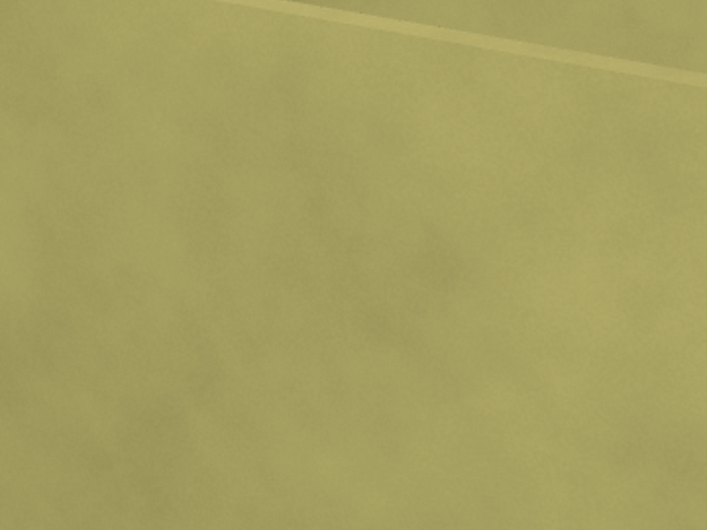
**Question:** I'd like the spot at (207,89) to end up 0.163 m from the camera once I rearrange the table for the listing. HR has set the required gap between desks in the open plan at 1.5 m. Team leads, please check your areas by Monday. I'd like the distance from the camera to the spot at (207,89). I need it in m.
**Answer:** 0.462 m

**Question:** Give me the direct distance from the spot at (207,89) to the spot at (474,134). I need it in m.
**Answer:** 0.064 m

